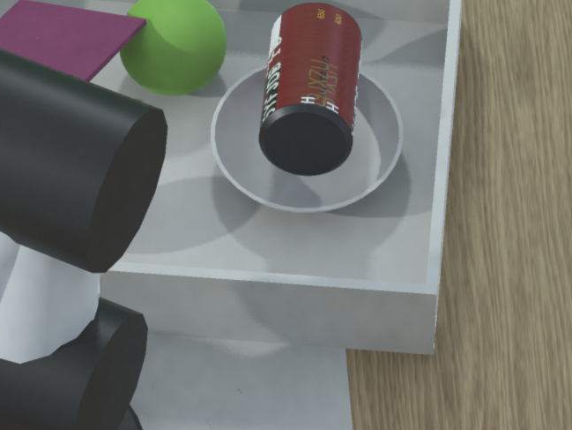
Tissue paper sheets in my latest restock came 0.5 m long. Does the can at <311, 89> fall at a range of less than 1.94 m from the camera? No
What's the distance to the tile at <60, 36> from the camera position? 2.5 m
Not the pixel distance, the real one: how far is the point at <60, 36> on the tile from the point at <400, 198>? 0.27 m
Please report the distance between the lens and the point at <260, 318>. 2.42 m
